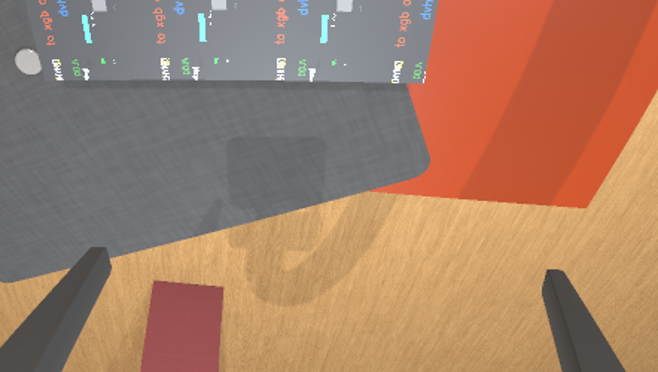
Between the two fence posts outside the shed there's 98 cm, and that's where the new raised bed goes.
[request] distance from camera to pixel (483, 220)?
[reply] 189.7 cm.
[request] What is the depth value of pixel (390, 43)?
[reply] 33.4 cm.
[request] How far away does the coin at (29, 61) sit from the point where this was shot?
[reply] 36.5 cm.
